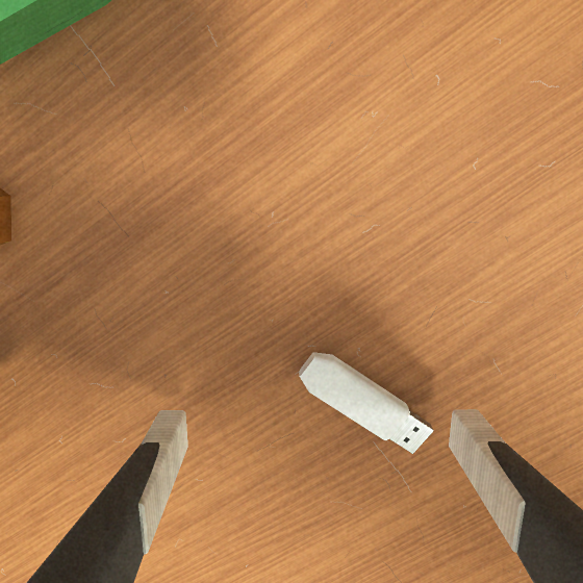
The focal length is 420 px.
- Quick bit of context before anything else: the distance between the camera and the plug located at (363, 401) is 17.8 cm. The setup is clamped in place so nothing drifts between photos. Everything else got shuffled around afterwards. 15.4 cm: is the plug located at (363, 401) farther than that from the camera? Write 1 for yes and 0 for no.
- 1
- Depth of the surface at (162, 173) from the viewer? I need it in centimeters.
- About 16.5 cm.
